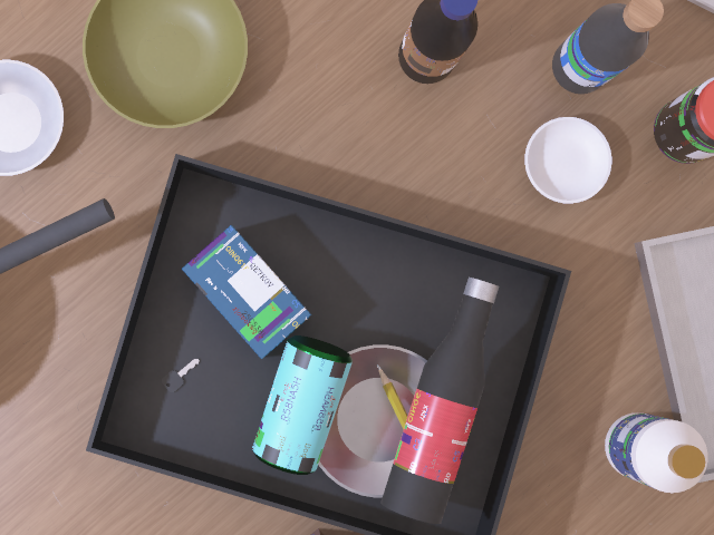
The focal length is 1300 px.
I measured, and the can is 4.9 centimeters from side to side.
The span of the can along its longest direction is 9.9 centimeters.
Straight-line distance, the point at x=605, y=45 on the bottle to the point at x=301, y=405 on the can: 33.3 centimeters.
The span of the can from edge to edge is 4.9 centimeters.
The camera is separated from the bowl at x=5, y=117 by 102.2 centimeters.
